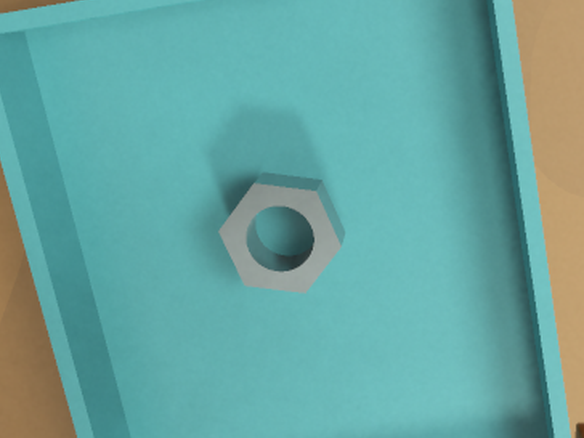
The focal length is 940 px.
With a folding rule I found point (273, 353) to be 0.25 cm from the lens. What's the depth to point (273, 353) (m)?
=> That 0.25 cm doesn't fit this picture. I'd estimate 0.249 m.
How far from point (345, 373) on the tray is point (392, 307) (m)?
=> About 0.022 m.
